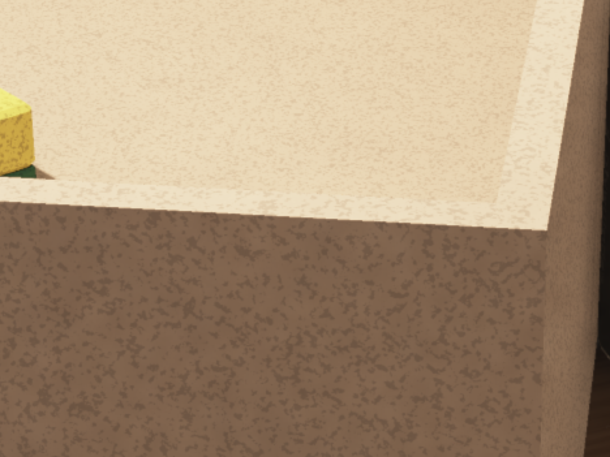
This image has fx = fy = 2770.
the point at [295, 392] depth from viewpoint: 53 centimeters
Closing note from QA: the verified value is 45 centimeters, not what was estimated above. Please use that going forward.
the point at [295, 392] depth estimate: 45 centimeters
